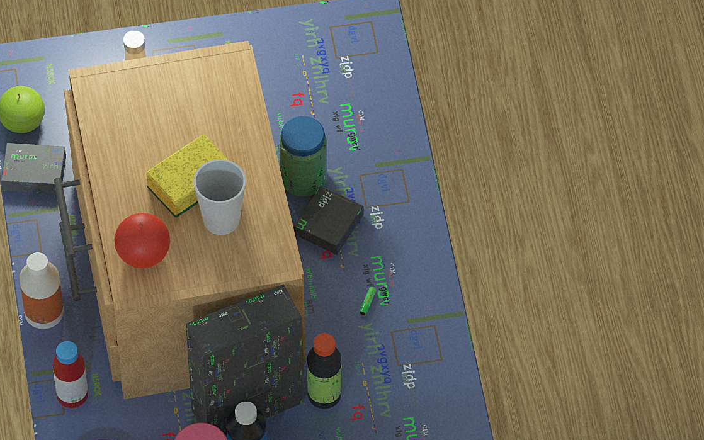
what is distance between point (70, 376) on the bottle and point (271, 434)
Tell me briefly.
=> roughly 30cm
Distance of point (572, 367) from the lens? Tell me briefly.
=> Roughly 614cm.
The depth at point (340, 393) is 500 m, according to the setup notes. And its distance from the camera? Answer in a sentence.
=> 500 m can't be right. It looks like about 500cm.
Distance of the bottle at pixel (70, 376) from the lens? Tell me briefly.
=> About 493cm.
